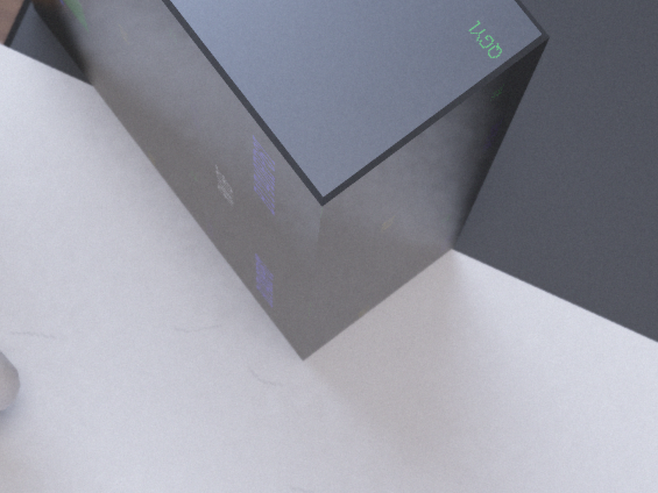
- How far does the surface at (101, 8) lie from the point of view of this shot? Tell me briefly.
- Approximately 36.9 centimeters.
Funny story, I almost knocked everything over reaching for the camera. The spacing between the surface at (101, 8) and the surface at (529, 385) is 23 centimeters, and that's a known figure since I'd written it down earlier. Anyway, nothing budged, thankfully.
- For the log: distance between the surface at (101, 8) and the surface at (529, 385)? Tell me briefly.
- It's 23 centimeters.
